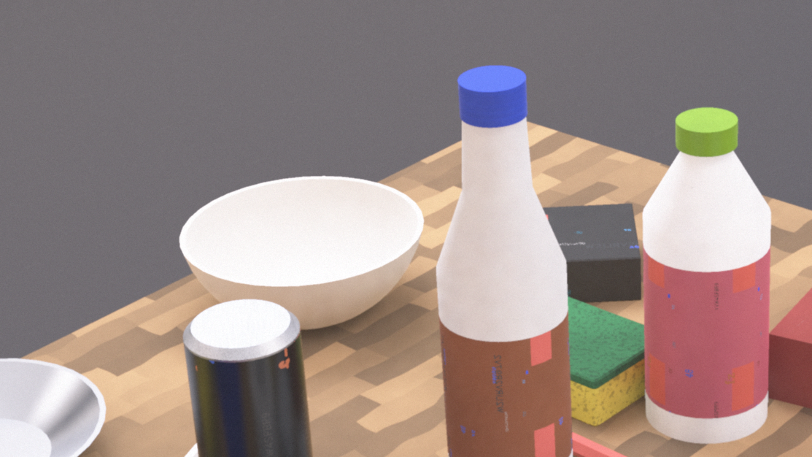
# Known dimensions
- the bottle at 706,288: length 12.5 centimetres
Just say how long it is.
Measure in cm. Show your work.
Real size = 12.5 cm, as given
There's nothing to calculate: the length is 12.5 cm.
